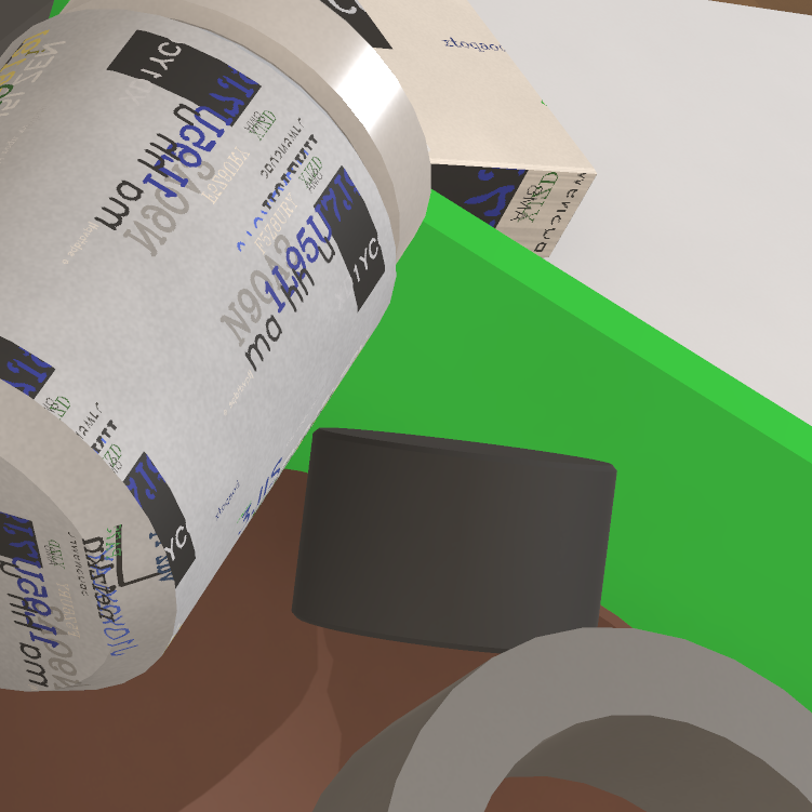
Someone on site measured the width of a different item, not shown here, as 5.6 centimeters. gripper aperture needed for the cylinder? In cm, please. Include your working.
Depth ≈ 55.7 cm
Edges: (302, 525), (604, 563)
Apparent size = √((604 − 302)² + (563 − 525)²) = 304 px
Focal length ≈ 3550 px
Physical size = depth × apparent size ÷ focal length = 55.7 × 304 ÷ 3550 = 4.8 cm
